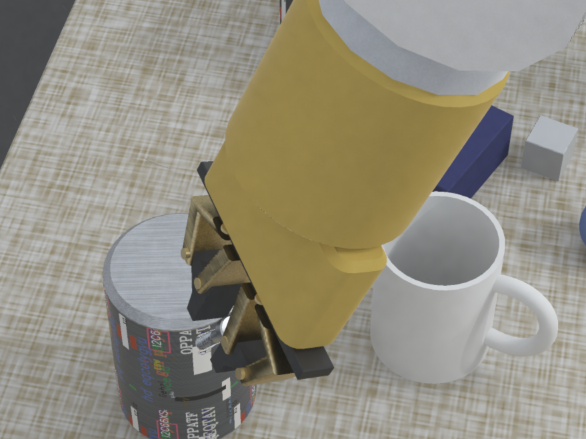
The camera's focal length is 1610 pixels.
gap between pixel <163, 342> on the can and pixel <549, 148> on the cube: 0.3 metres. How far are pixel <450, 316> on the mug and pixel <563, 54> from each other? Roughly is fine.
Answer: 0.28 metres
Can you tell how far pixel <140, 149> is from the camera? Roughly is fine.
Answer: 0.99 metres
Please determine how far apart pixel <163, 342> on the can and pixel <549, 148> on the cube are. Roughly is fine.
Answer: 0.3 metres
